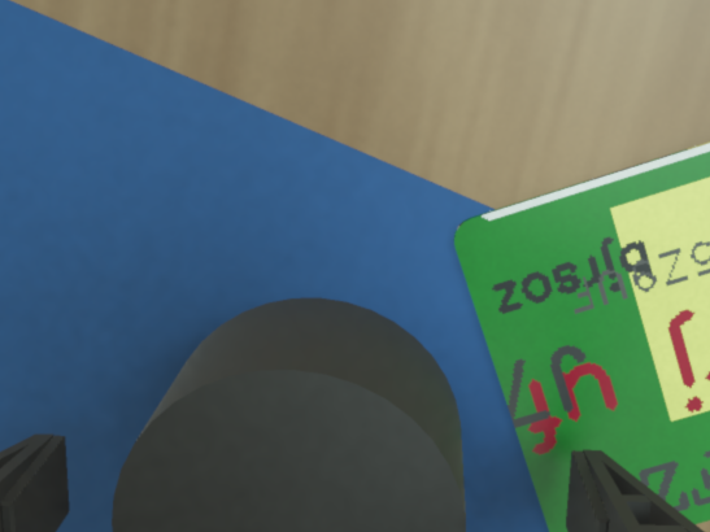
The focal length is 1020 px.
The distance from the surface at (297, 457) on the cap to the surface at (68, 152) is 5 centimetres.
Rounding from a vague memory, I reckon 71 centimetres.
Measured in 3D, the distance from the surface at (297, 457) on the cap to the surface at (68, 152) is 5 centimetres.
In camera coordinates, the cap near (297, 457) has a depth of 12 centimetres.
